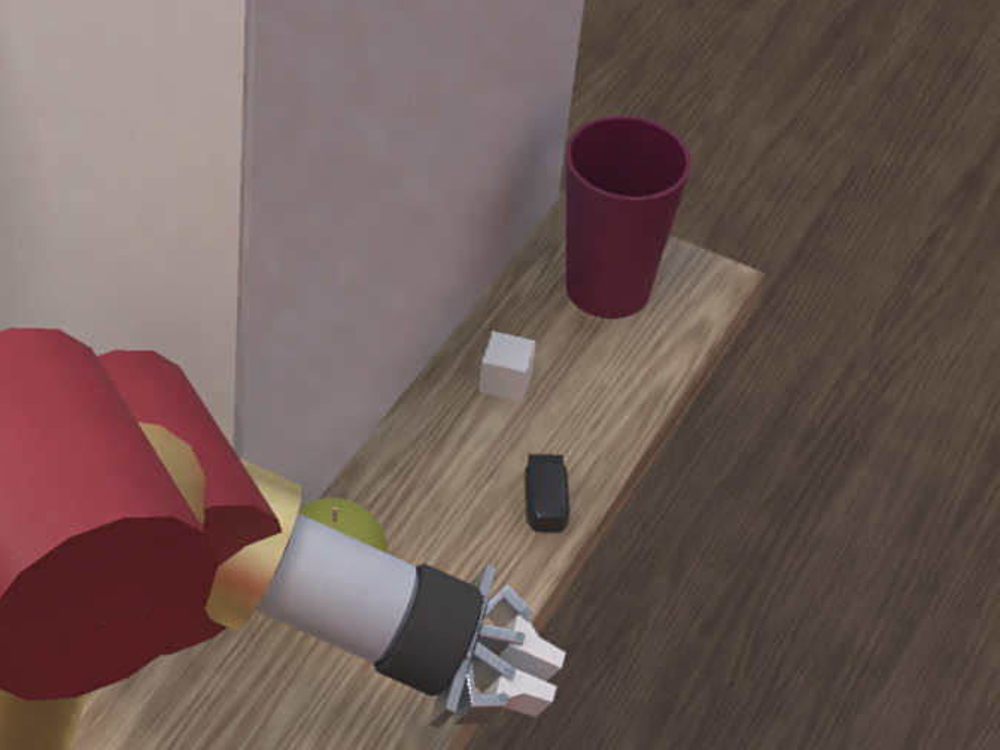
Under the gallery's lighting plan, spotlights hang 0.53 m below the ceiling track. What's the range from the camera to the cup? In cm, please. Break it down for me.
Physical size ≈ 6.6 cm
Opposite edges: (566, 200), (668, 233)
Apparent size = √((668 - 566)² + (233 - 200)²) = 107 px
Focal length ≈ 2900 px
Distance = focal length · physical size / apparent size = 2900 · 6.6 / 107 = 178.9 cm
